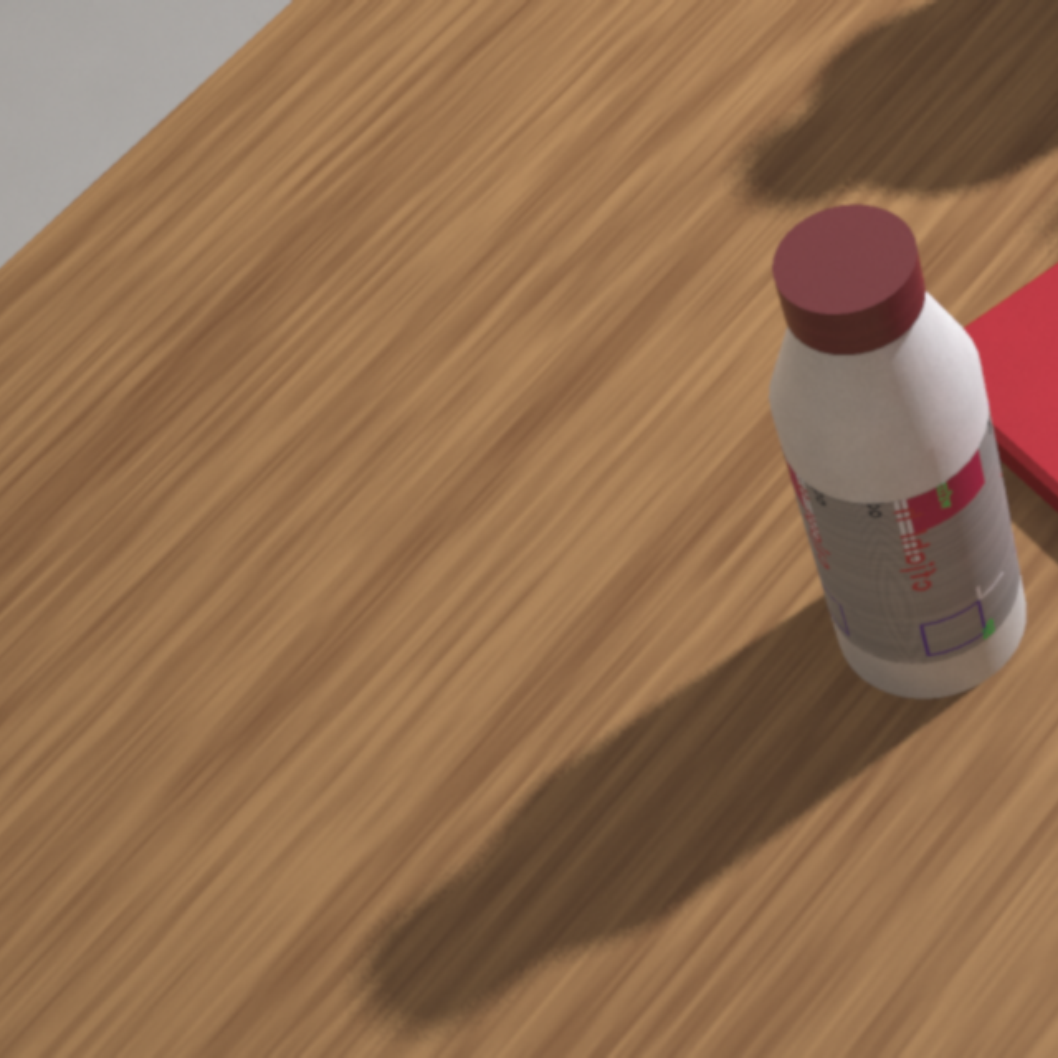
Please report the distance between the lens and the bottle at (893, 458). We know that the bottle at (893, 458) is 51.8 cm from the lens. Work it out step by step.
Distance from the camera ≈ 51.8 cm (from the question)
There's nothing to calculate: the depth is 51.8 cm.
